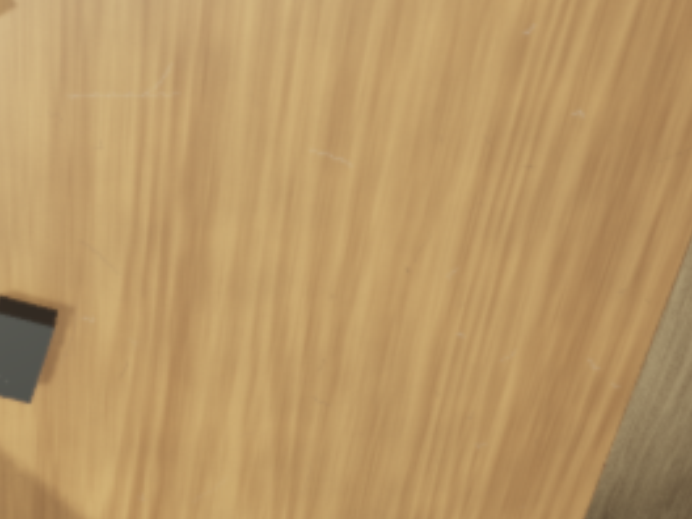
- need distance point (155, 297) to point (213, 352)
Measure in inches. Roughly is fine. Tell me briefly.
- That's roughly 1 in.
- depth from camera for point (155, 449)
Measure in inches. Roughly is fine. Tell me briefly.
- 15 in or so.
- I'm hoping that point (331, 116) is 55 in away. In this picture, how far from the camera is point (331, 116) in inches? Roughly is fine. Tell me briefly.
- 13 in or so.
